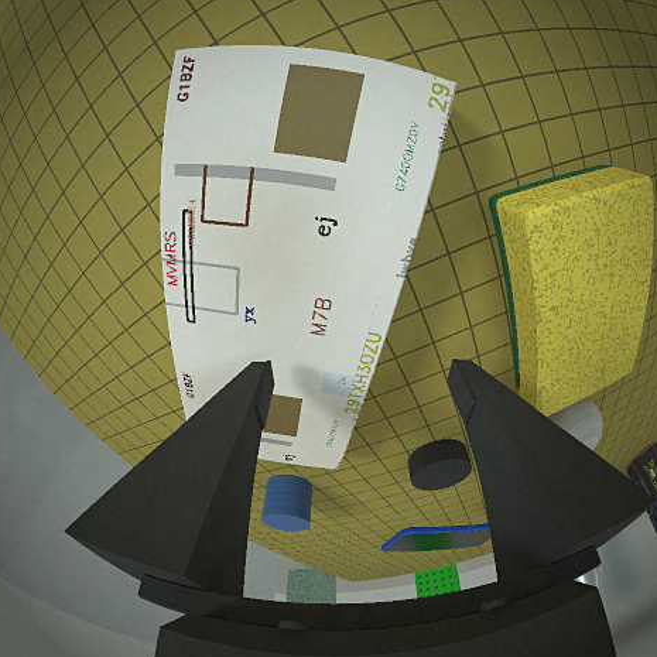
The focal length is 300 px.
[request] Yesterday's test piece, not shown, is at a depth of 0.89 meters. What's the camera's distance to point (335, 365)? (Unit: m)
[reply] 0.12 meters
